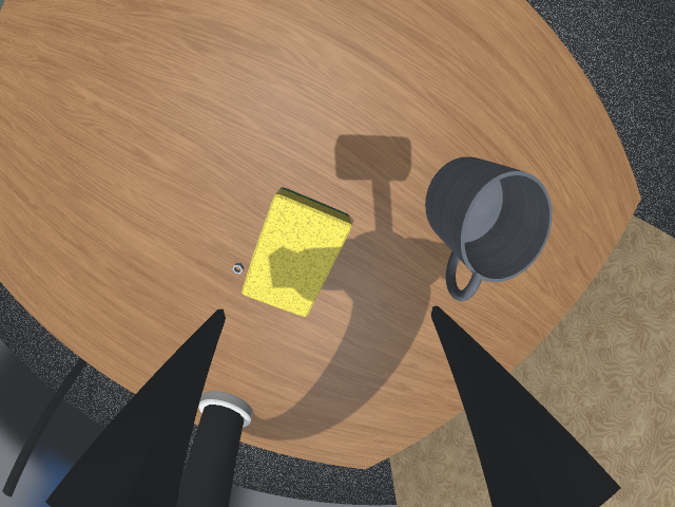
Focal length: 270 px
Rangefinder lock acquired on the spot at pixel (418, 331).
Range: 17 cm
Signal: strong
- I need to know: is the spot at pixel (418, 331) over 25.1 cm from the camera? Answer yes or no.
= no
